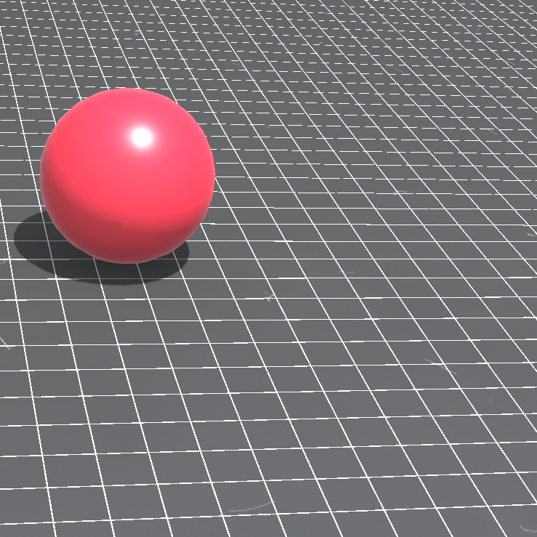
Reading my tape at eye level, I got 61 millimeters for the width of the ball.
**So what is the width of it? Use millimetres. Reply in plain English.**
61 millimeters wide.

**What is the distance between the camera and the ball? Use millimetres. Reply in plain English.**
It's 478 millimeters away.

